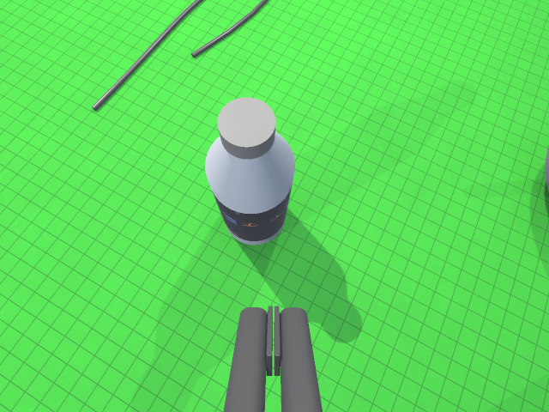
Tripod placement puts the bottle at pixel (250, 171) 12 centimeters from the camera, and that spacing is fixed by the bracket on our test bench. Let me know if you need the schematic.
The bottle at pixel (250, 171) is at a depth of 12 centimeters.
